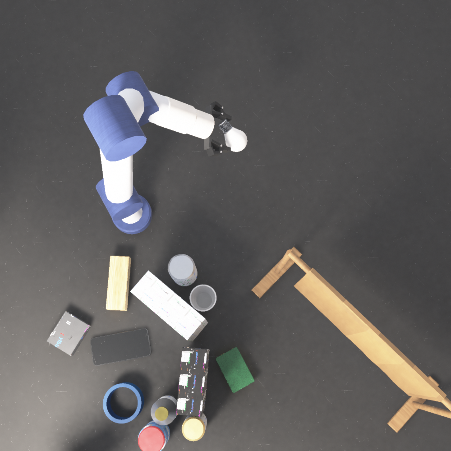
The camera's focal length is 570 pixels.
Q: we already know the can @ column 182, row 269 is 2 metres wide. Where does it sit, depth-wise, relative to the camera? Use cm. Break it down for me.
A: 2 metres can't be right, so I'll go by the picture.
Actual span ≈ 6.4 cm
Endpoints: (172, 277), (194, 262)
Span in the image = √((194 − 172)² + (277 − 262)²) = 27 px
Distance = focal length × actual span / span in the image = 570 × 6.4 / 27 = 135.1 cm
